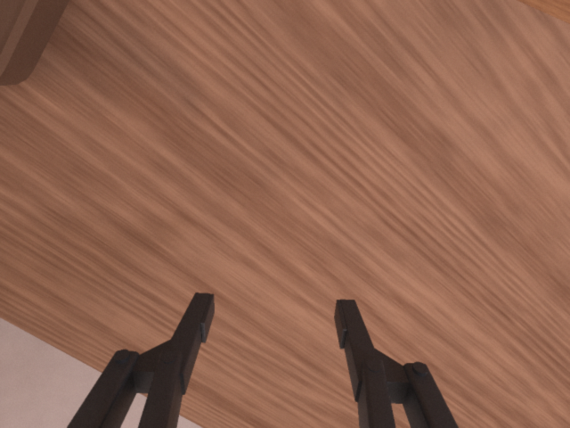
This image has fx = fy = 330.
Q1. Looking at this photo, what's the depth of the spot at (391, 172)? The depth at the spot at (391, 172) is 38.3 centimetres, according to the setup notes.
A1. Using the given value, 38.3 centimetres.

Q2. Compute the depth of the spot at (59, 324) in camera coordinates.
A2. It's 46.6 centimetres away.

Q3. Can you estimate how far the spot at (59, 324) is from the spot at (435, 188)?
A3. Straight line: 53.3 centimetres.

